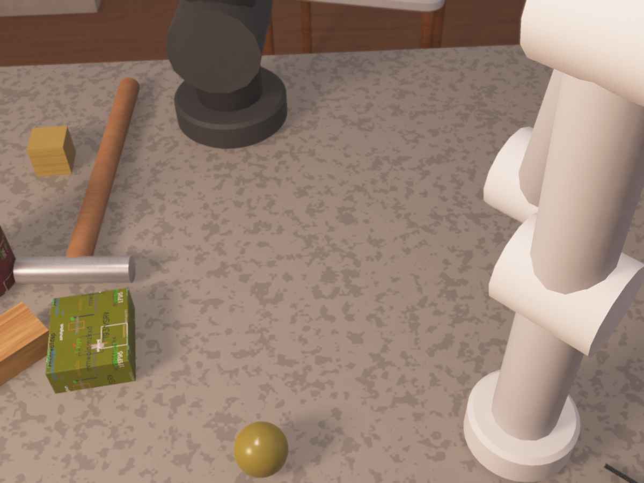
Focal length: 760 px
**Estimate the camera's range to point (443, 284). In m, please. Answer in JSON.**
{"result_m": 0.739}

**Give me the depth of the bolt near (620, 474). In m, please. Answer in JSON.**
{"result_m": 0.594}

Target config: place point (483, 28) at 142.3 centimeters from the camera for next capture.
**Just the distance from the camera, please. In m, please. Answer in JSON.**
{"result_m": 2.445}

